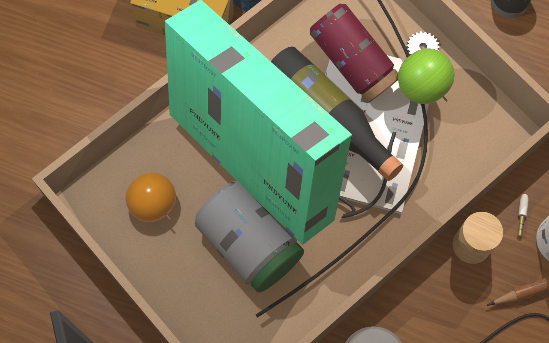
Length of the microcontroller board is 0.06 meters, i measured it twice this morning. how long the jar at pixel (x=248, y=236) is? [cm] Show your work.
Depth ≈ 128.5 cm
Opposite edges: (208, 199), (284, 274)
Apparent span = √((284 - 208)² + (274 - 199)²) = 107 px
Focal length ≈ 990 px
True span = depth × apparent span / focal length = 128.5 × 107 / 990 = 13.9 cm
